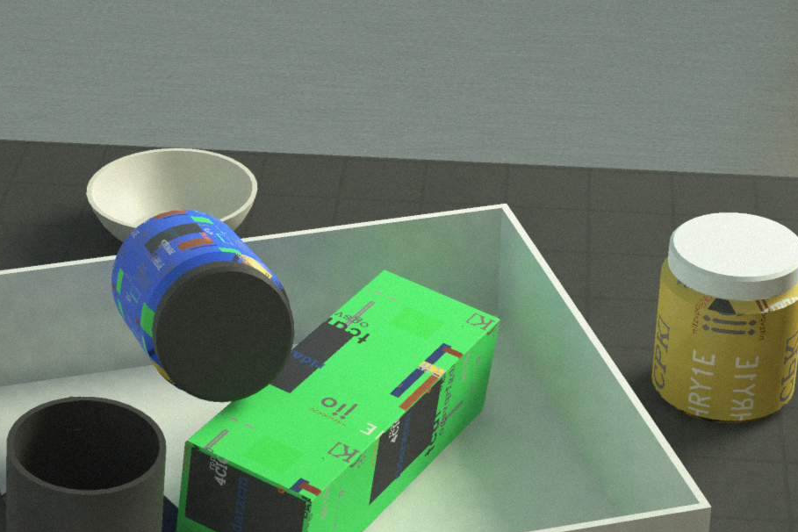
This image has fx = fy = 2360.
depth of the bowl 148.7 cm
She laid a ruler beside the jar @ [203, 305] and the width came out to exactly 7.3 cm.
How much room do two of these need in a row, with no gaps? 14.6 cm
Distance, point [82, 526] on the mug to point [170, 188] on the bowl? 47.9 cm
